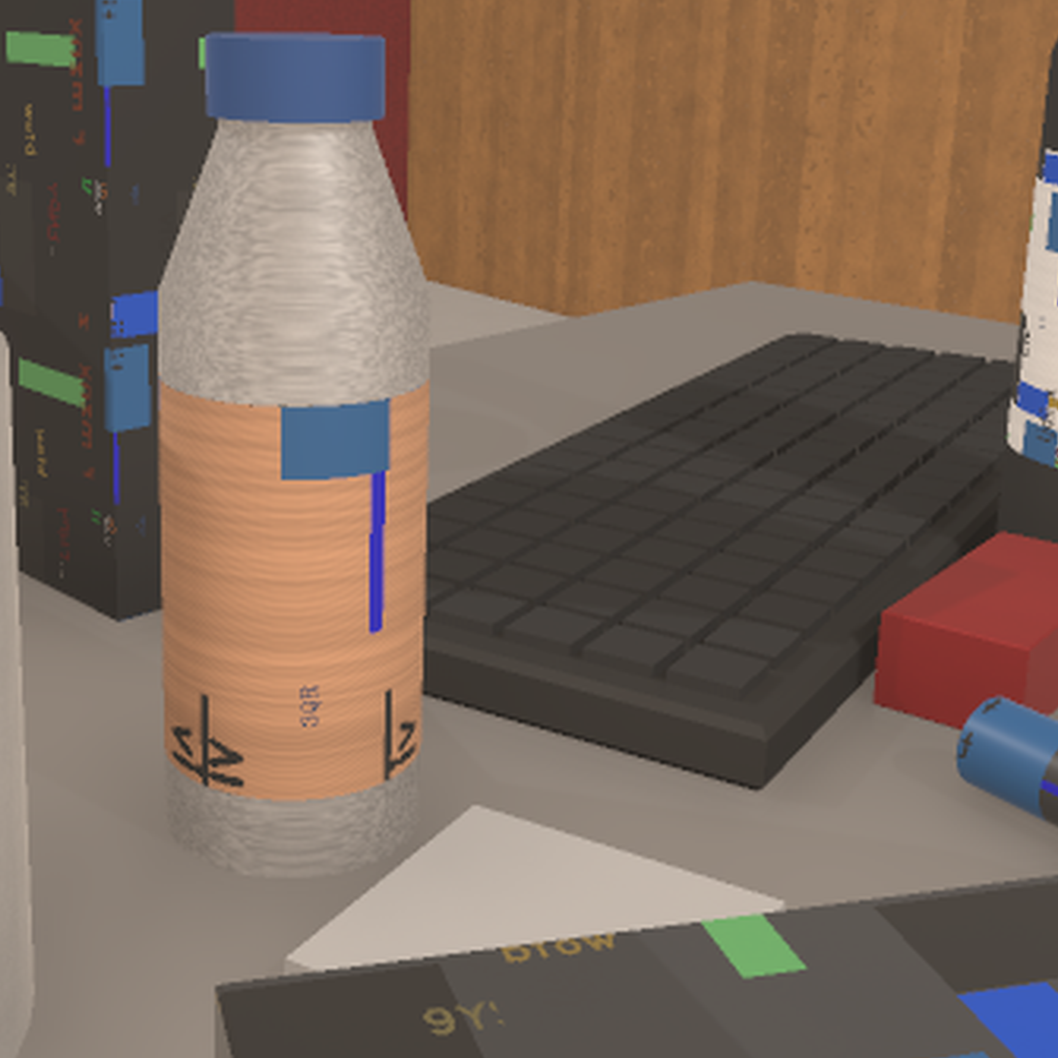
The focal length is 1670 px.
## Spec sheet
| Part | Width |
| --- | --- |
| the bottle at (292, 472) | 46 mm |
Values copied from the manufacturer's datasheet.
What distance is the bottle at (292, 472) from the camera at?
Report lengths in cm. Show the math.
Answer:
True size ~ 4.6 cm (your figure)
Opposite edges: (159, 454), (427, 454)
Apparent size = 427 - 159 = 268 px
Depth = focal length * true size / apparent size = 1670 * 4.6 / 268 = 28.7 cm
